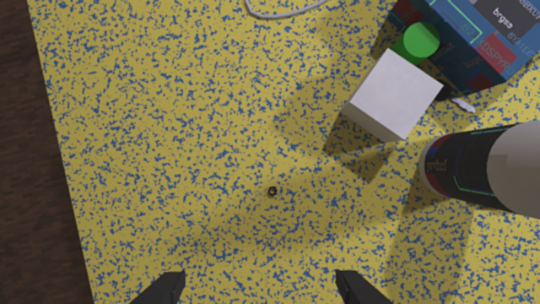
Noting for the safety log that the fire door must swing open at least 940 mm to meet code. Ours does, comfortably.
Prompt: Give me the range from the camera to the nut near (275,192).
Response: ~361 mm

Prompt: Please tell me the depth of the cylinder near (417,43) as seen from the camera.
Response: ~307 mm

